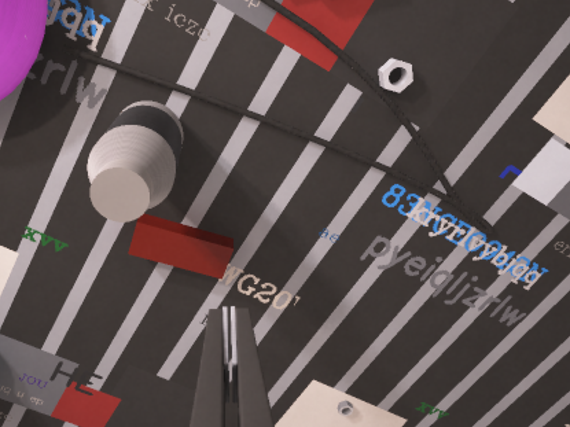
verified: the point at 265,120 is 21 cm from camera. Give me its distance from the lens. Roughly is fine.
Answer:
21 cm.
